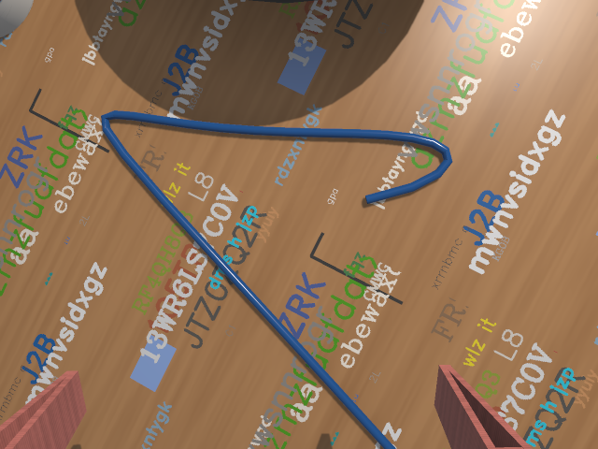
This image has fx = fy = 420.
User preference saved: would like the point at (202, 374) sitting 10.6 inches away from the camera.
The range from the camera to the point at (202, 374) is 7.6 inches.
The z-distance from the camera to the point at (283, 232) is 7.5 inches.
